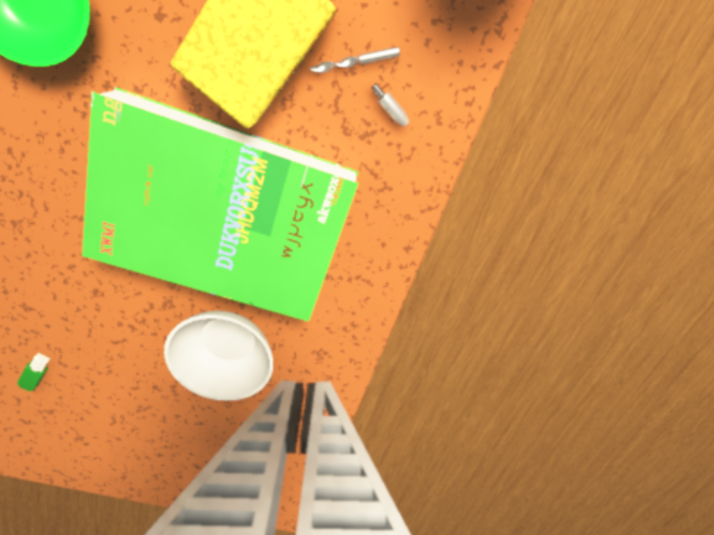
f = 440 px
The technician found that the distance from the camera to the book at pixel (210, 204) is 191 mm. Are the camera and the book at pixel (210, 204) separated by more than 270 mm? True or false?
false
